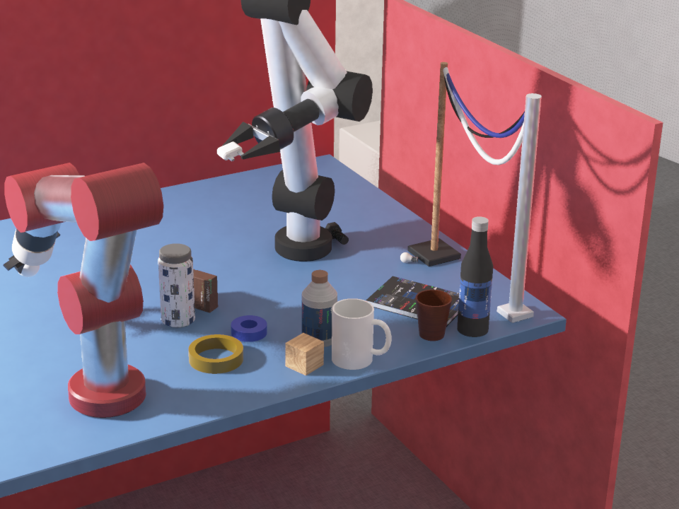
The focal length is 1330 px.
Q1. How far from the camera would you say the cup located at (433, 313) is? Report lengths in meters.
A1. Depth: 2.47 m.

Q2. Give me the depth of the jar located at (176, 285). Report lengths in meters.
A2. Roughly 2.49 m.

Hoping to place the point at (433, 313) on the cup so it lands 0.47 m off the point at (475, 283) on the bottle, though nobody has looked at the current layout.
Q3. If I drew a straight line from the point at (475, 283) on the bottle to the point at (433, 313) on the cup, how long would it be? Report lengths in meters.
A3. Around 0.1 m.

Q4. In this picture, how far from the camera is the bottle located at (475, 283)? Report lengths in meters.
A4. That's 2.47 m.

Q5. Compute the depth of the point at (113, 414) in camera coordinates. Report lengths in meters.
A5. The camera is 2.26 m from the point at (113, 414).

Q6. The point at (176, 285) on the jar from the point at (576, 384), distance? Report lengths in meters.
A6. That's roughly 0.93 m.

